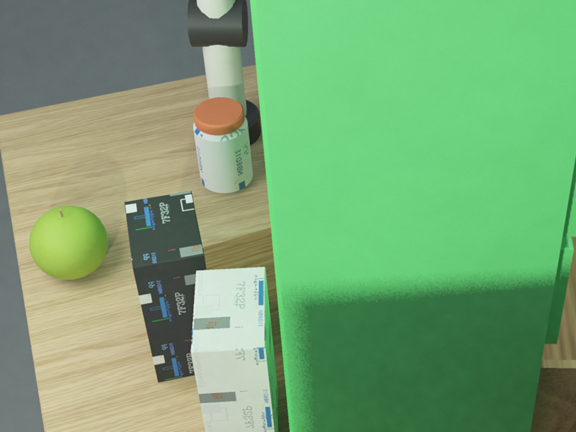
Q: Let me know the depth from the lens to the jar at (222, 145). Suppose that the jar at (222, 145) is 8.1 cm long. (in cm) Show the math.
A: Physical size = 8.1 cm (from the question)
Edges: (217, 97), (227, 193)
Apparent size = √((227 − 217)² + (193 − 97)²) = 97 px
Focal length ≈ 1040 px
Distance from the camera = focal length × physical size / apparent size = 1040 × 8.1 / 97 = 86.8 cm
